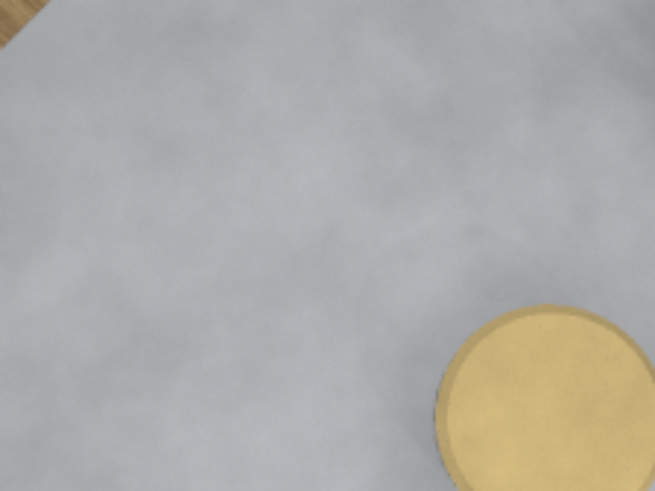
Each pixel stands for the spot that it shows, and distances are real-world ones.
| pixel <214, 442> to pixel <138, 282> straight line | 73 mm |
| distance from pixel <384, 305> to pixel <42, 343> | 140 mm |
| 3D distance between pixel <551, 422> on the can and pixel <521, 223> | 90 mm |
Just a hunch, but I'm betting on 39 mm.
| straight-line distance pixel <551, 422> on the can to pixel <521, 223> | 90 mm |
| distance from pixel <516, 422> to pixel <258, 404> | 105 mm |
